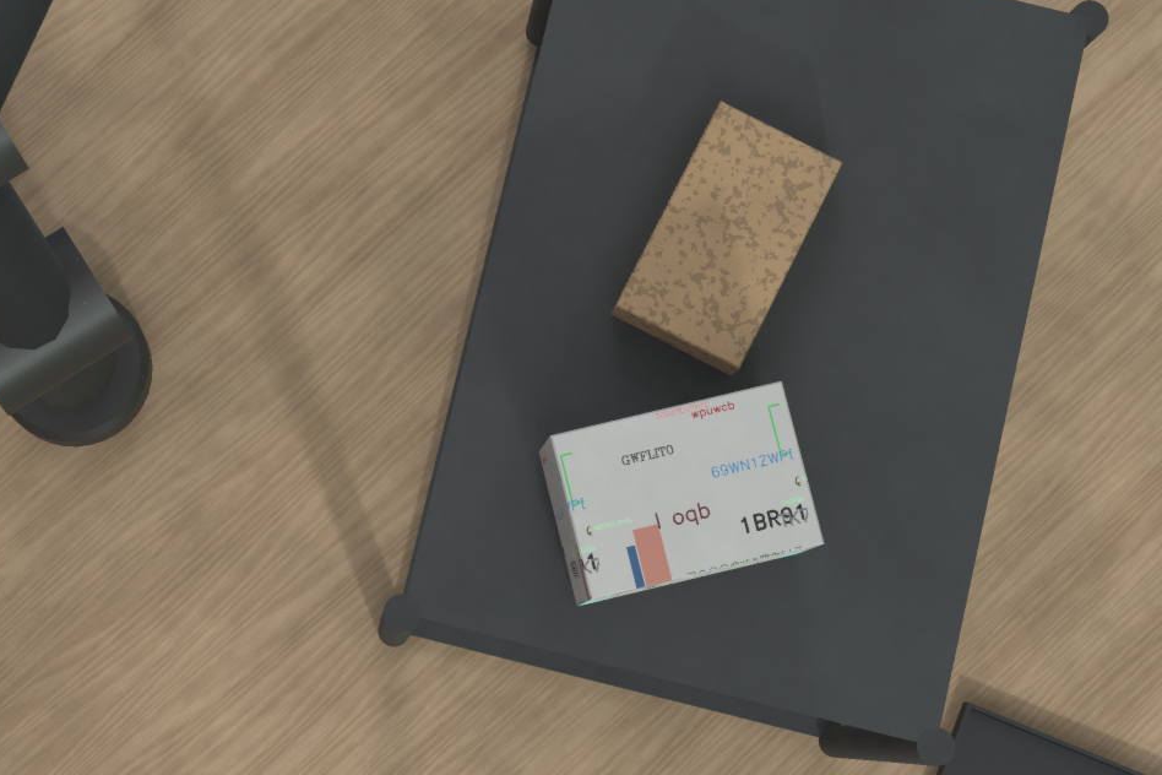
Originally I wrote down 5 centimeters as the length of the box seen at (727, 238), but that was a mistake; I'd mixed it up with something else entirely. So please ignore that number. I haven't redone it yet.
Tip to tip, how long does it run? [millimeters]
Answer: 108 mm
